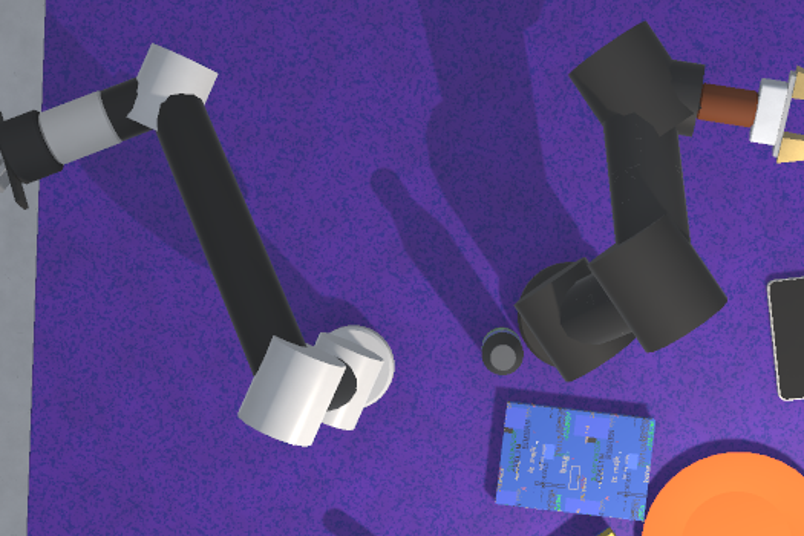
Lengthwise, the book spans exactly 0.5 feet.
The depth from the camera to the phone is 4.1 feet.
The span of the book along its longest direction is 0.5 feet.
